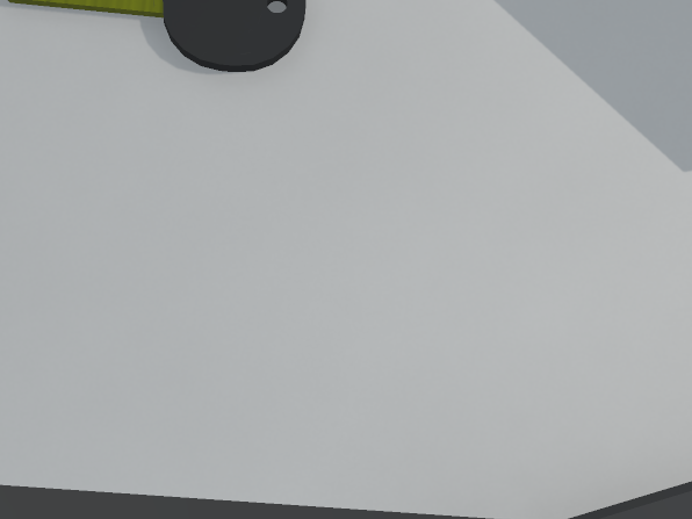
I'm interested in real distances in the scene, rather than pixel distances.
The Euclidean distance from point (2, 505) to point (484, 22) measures 21 cm.
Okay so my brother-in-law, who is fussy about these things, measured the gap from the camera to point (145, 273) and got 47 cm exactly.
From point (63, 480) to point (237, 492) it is 3 cm.
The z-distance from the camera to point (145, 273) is 47 cm.
